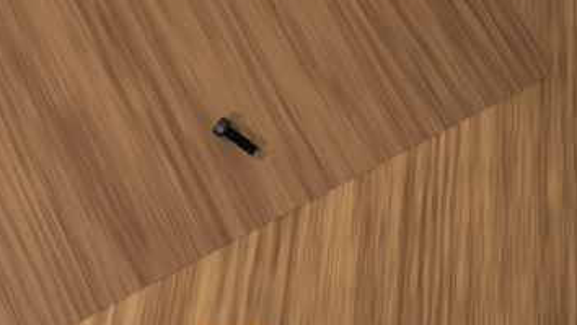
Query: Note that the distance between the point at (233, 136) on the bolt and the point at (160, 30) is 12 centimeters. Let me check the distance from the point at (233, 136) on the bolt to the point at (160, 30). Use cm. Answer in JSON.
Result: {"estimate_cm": 12}
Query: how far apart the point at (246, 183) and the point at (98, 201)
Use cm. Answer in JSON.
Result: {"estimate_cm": 12.2}
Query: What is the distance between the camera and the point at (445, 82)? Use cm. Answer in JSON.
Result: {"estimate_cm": 56.1}
